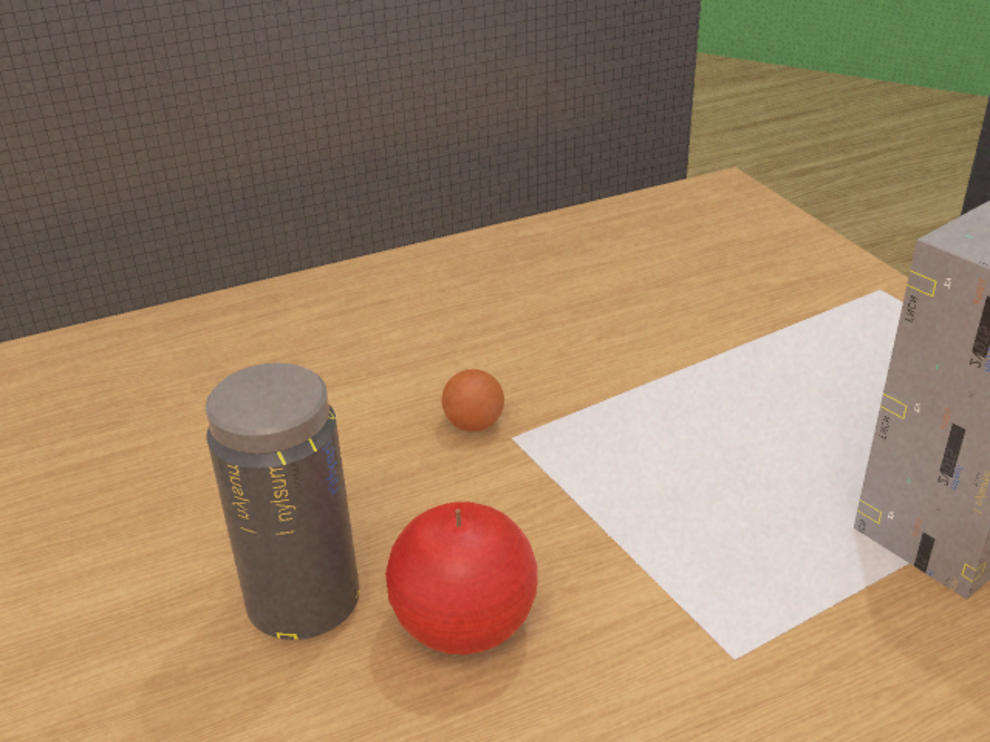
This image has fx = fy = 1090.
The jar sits 54.1 centimeters from the camera.
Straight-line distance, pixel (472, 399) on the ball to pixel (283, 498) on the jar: 21 centimeters.
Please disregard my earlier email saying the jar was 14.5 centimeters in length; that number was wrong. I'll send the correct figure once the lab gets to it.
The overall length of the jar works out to 15.5 centimeters.
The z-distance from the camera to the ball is 72.6 centimeters.
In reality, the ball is 4 centimeters wide.
